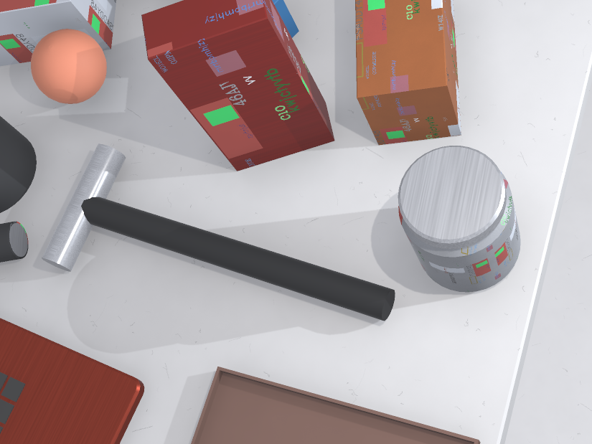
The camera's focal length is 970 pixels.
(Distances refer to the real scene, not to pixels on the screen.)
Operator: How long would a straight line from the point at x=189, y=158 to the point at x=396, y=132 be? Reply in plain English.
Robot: I'd say 18.5 cm.
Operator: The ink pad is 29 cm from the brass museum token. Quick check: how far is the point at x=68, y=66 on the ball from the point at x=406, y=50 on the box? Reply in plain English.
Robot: About 30.3 cm.
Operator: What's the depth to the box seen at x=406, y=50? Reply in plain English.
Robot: I'd estimate 71.9 cm.
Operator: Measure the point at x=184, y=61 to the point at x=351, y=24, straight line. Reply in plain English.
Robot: ~22.4 cm
